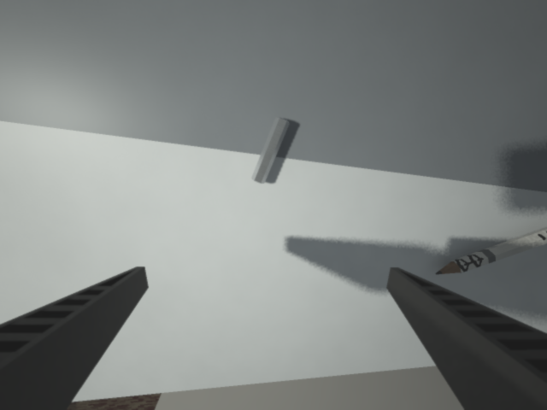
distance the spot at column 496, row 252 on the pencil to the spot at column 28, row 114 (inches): 12.2
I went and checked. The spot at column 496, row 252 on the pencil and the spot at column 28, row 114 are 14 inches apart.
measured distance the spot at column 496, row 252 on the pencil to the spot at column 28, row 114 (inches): 14
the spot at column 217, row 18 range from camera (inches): 4.9
